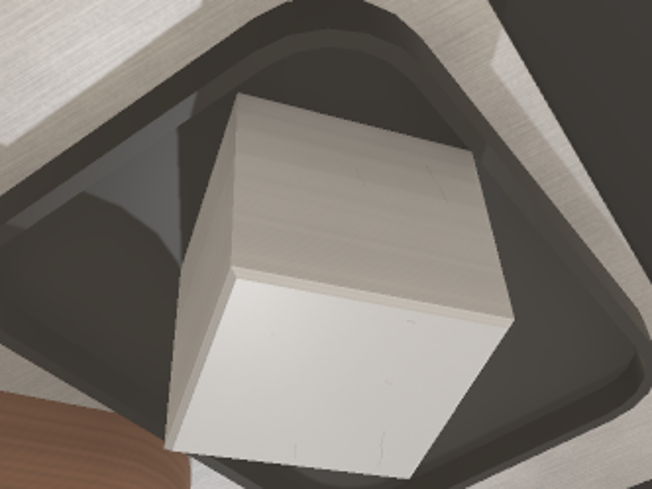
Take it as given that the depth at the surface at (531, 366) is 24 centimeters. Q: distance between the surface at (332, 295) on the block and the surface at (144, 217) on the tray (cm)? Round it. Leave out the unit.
7
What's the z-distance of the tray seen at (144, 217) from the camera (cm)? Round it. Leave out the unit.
20
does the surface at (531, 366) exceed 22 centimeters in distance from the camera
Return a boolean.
true
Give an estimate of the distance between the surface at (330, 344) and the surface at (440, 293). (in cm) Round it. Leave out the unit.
2
